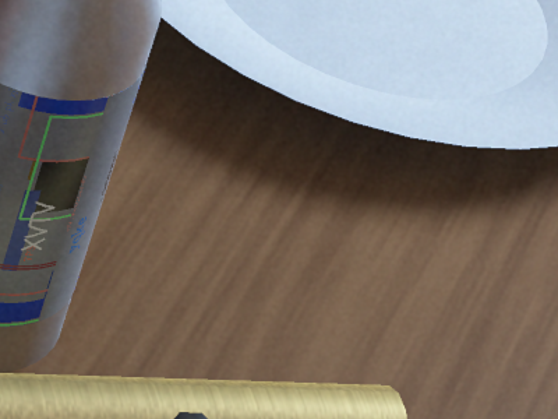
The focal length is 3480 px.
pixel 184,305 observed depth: 88.2 cm
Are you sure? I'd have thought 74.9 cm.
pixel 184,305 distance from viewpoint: 88.2 cm
